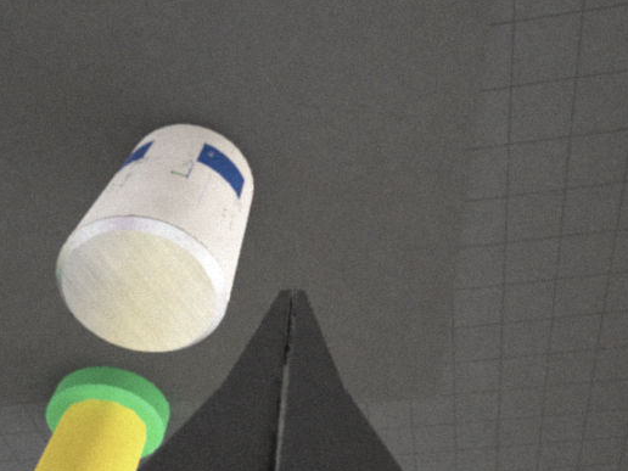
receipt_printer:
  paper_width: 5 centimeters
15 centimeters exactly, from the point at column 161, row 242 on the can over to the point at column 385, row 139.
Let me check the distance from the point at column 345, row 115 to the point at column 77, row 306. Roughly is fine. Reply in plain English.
From the point at column 345, row 115 to the point at column 77, row 306 it is 17 centimeters.
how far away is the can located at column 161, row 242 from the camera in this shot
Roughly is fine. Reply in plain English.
Seen from the camera, the can located at column 161, row 242 lies at a depth of 22 centimeters.
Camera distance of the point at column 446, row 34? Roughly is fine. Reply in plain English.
The point at column 446, row 34 has a depth from the camera of 28 centimeters.
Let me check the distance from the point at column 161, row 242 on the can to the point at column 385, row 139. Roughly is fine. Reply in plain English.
The vector from the point at column 161, row 242 on the can to the point at column 385, row 139 has a length of 15 centimeters.
